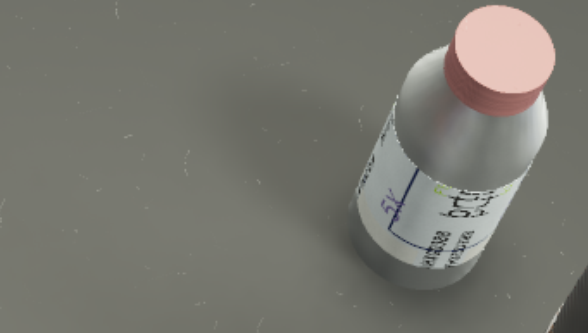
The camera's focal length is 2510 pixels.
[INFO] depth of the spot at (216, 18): 84cm
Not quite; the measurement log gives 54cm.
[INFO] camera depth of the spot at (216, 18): 54cm
